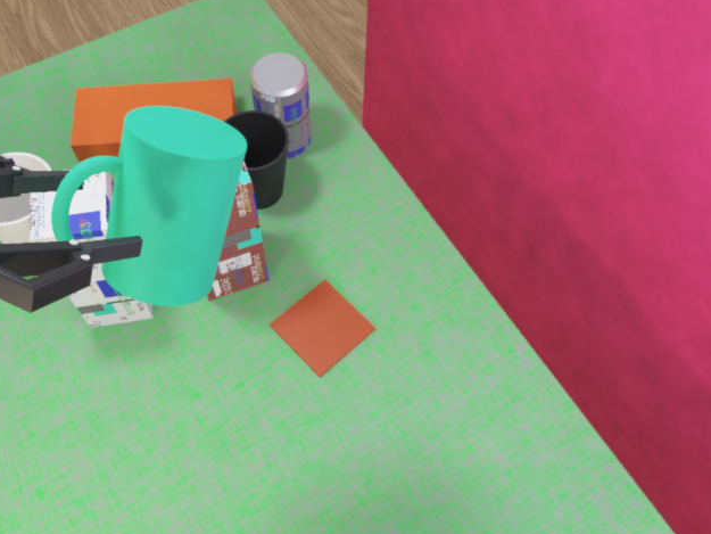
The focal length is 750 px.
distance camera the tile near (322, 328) 0.825 meters
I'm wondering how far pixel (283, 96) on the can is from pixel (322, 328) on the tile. 0.261 meters
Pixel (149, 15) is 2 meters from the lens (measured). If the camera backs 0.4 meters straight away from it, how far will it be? 2.4 meters
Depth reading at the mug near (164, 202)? 0.438 meters
